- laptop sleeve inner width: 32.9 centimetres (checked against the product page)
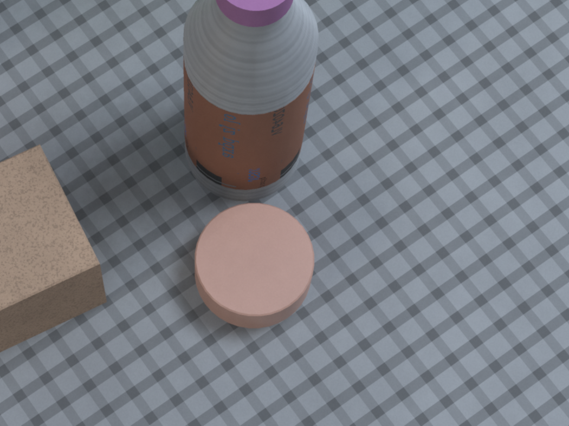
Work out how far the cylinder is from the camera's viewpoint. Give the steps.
Real size ≈ 5.2 cm
Edges: (194, 265), (314, 265)
Apparent size = 314 - 194 = 120 px
Focal length ≈ 1590 px
Distance from the camera = focal length * real size / apparent size = 1590 * 5.2 / 120 = 68.9 cm
